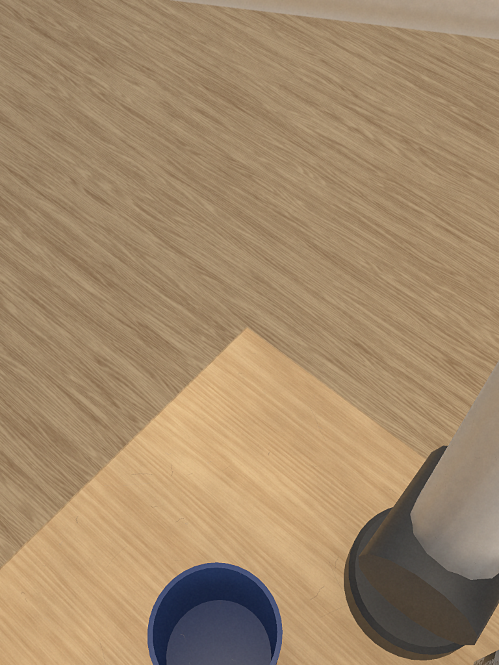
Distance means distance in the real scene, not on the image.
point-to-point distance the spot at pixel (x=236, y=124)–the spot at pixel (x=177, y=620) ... 1713 mm
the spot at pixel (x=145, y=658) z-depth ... 493 mm
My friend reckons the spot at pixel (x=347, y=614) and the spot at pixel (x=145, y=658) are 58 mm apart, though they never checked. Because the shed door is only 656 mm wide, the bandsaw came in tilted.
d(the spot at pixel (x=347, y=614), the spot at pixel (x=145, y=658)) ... 142 mm
